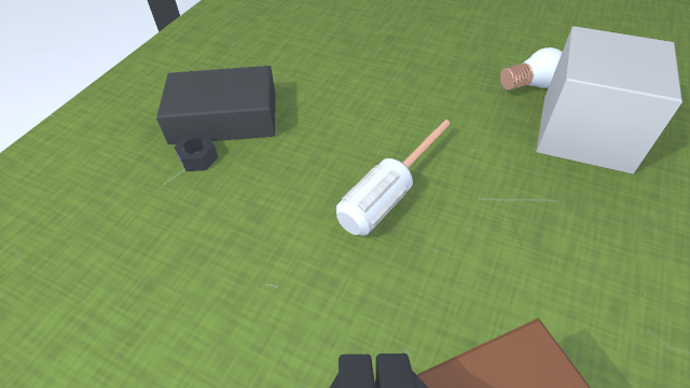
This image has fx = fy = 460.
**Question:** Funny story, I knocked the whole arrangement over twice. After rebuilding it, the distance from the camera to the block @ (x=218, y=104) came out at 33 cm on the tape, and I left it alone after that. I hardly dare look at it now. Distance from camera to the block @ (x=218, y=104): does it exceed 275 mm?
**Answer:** Yes

